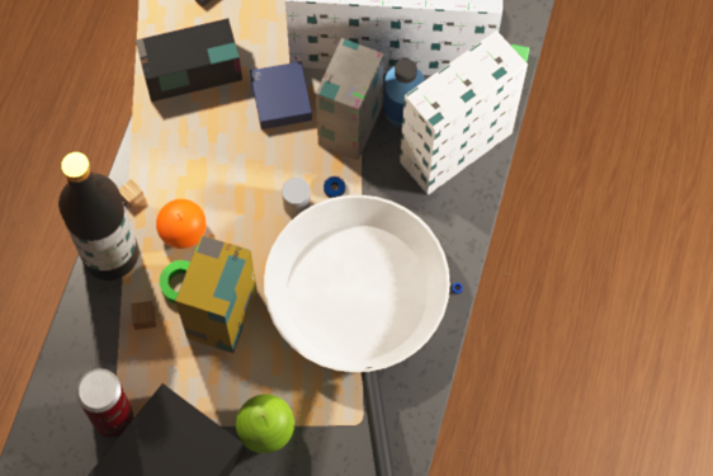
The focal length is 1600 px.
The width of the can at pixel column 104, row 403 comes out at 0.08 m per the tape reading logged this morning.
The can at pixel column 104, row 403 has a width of 0.08 m.
